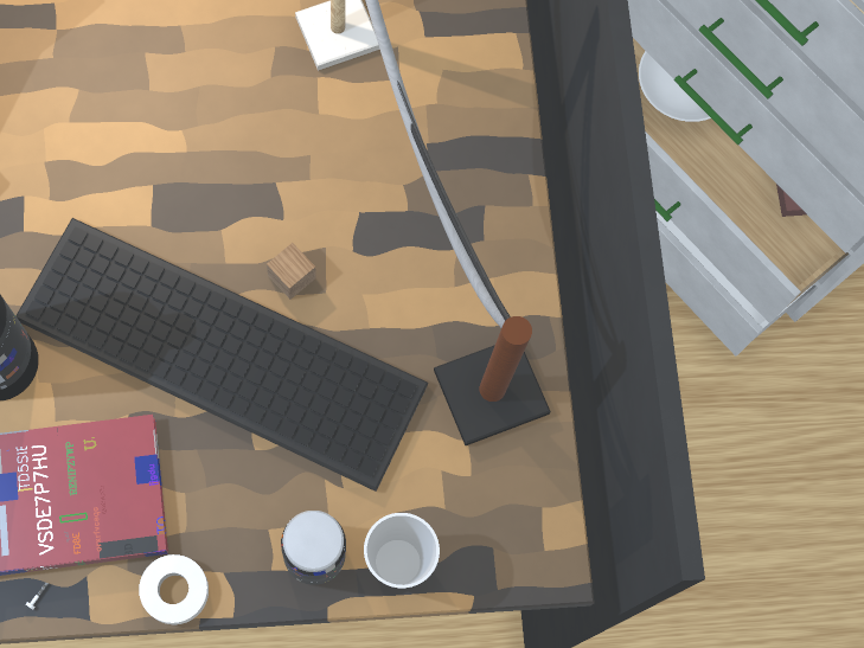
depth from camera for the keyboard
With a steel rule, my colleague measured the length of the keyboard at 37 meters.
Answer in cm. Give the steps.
37 meters can't be right, so I'll go by the picture.
Real size ≈ 43.3 cm
Opposite edges: (44, 267), (402, 437)
Size in pixels = √((402 - 44)² + (437 - 267)²) = 396 px
Focal length ≈ 1410 px
Depth = focal length × real size / size in pixels = 1410 × 43.3 / 396 = 154.2 cm
